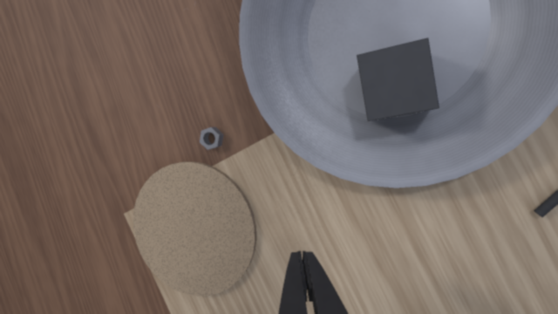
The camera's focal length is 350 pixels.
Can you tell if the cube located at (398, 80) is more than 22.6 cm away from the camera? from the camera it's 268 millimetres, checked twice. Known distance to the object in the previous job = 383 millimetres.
yep
